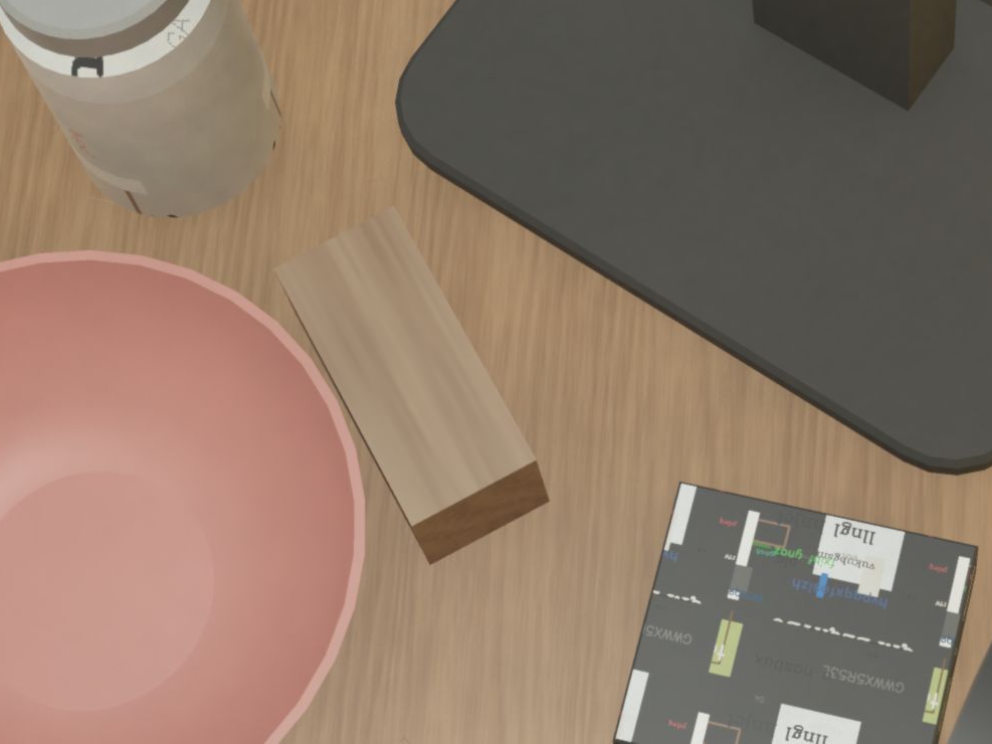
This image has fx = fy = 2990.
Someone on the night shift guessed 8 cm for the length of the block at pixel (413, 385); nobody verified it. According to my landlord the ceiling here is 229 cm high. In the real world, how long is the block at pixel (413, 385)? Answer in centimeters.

9.6 cm.

